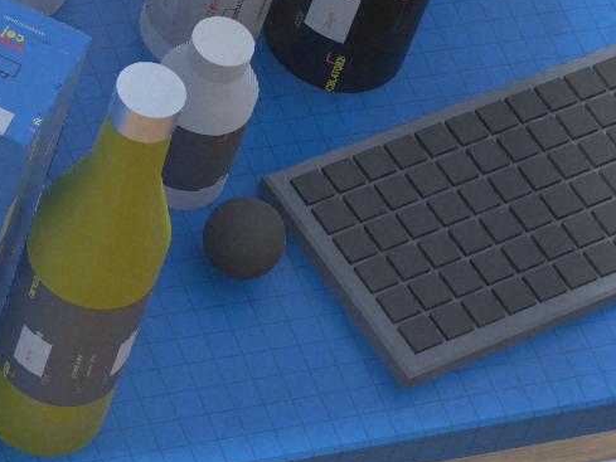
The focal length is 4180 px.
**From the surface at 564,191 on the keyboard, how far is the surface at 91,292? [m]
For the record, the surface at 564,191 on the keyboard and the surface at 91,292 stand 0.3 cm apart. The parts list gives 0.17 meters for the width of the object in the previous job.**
Roughly 0.3 meters. The 0.3 cm figure must have the wrong number or unit.

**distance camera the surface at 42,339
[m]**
1.8 meters

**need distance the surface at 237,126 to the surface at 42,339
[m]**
0.2 meters

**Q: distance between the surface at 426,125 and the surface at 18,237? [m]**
0.3 meters

